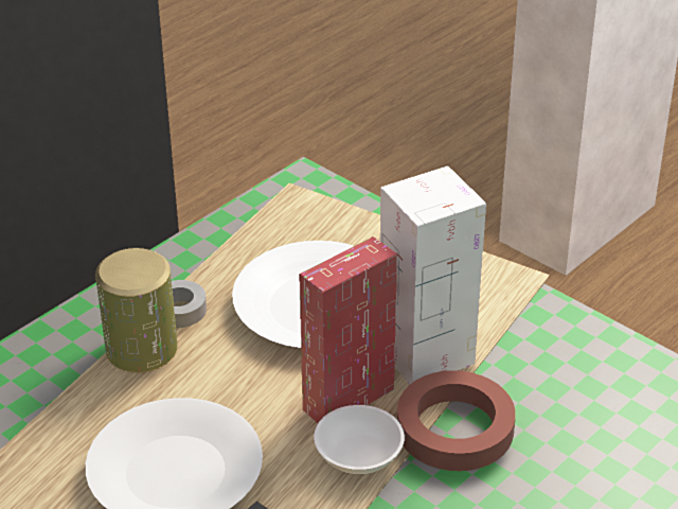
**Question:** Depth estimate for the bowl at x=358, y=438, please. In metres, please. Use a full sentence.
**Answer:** The z-distance from the camera to the bowl at x=358, y=438 is 1.4 m.

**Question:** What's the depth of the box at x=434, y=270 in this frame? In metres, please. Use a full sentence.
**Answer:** The range from the camera to the box at x=434, y=270 is 1.4 m.

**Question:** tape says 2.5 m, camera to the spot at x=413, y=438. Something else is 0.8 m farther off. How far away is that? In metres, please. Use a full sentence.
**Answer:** Going by the figure you gave, it's 3.3 m.

